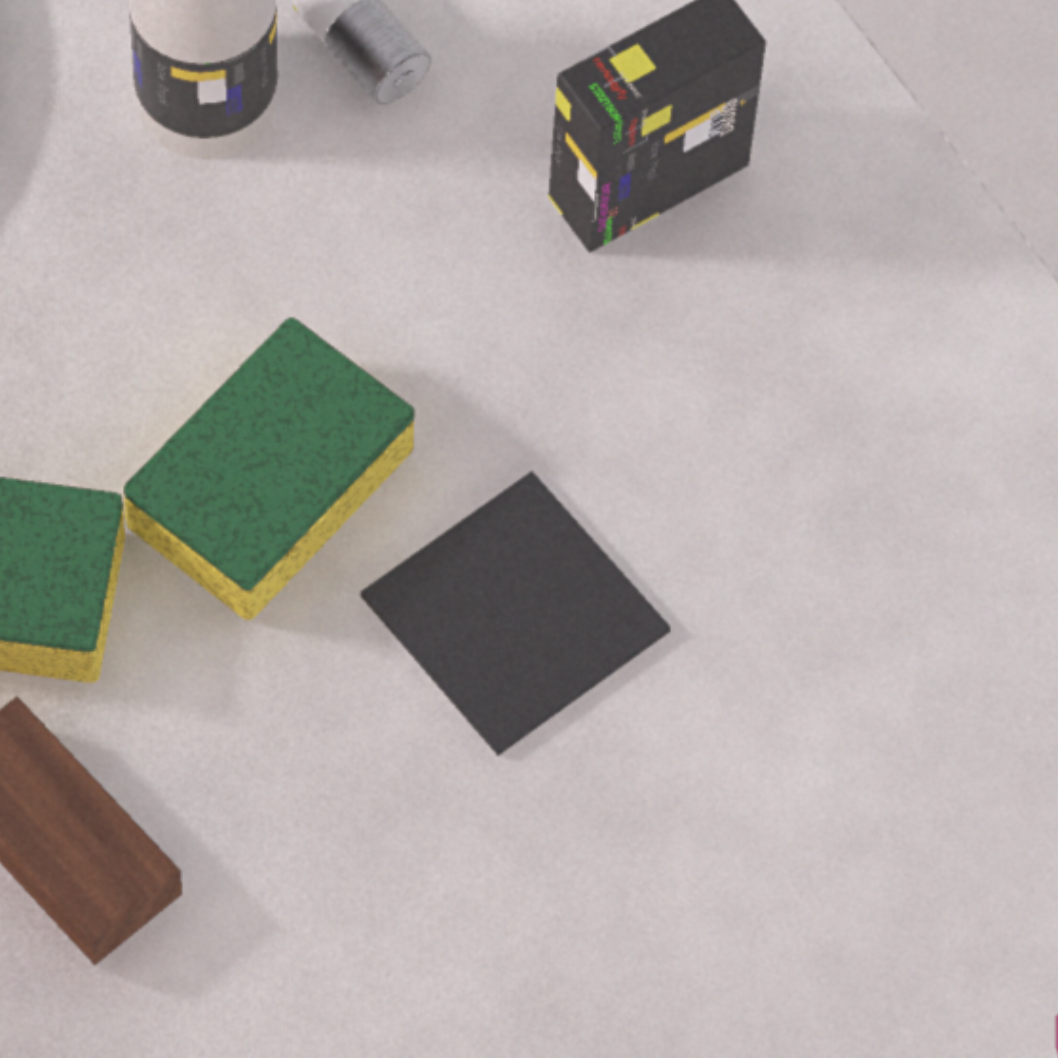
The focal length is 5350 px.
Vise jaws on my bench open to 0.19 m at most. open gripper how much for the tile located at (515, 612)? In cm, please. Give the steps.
Depth ≈ 183.5 cm
Edge pixels: (427, 675), (601, 549)
Size in the image = √((601 − 427)² + (675 − 549)²) = 215 px
True size = depth × size in the image ÷ focal length = 183.5 × 215 ÷ 5350 = 7.4 cm
